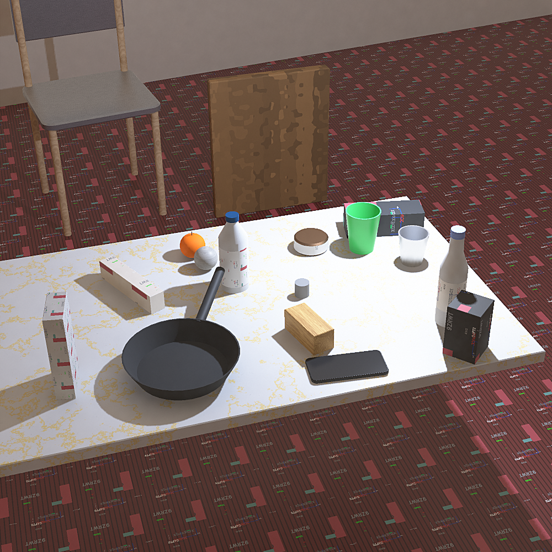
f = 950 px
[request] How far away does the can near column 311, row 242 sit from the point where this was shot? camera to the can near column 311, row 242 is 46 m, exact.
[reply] It looks closer to 2.3 m, so I'd double-check that 46 m.
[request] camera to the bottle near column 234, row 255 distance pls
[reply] ~2.12 m.
